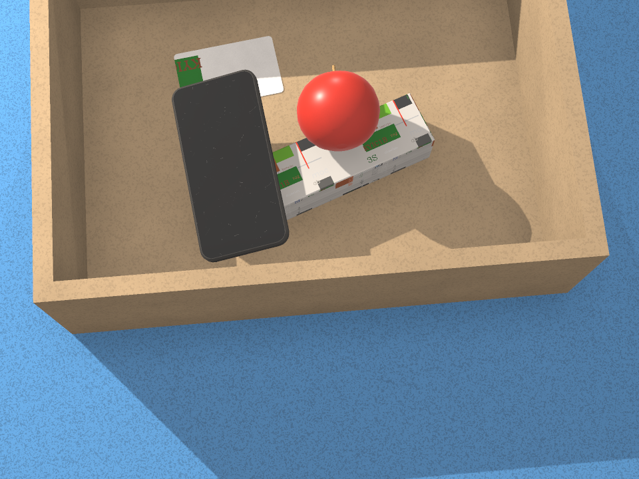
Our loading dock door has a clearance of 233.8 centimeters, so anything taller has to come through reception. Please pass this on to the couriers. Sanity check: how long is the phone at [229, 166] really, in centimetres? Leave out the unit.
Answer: 14.5
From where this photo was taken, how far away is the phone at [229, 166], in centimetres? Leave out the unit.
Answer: 79
